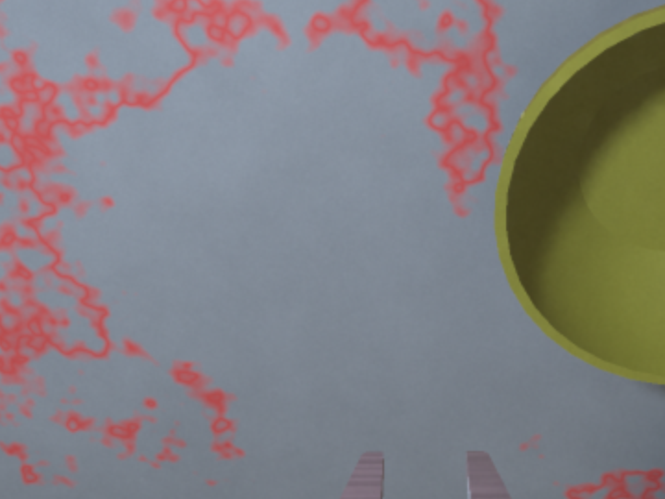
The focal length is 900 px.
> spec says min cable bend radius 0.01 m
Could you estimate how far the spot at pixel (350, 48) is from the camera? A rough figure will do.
0.25 m
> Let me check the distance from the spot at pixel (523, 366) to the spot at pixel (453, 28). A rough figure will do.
0.11 m
